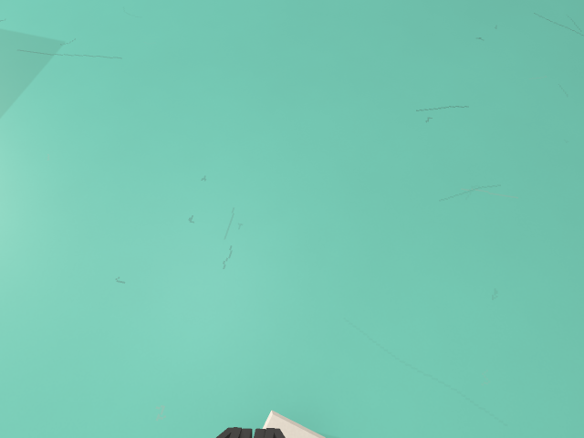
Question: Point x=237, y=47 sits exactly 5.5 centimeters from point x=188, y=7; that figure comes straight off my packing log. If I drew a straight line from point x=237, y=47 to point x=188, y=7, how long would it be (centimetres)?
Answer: 5.5 centimeters

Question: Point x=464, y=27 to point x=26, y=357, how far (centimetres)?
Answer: roughly 30 centimeters

